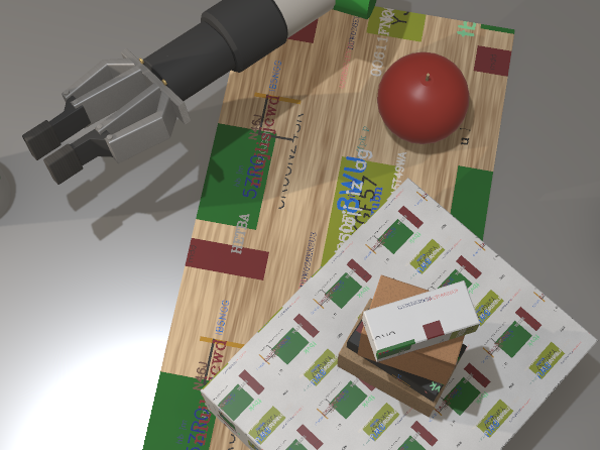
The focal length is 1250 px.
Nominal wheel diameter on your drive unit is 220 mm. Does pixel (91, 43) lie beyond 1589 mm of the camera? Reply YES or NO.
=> NO
